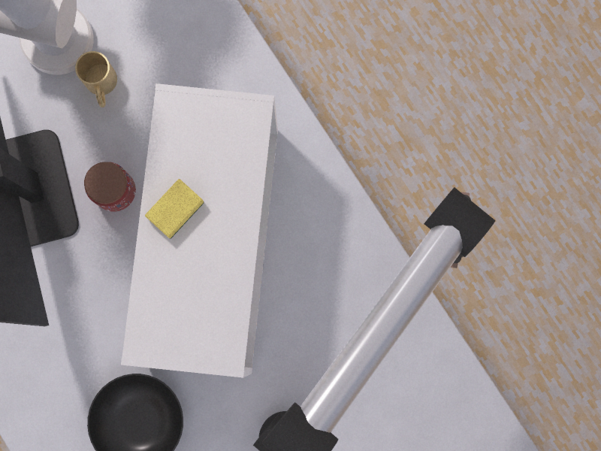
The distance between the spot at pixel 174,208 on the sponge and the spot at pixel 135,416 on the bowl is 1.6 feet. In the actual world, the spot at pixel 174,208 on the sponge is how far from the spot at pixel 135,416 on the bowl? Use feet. 1.6
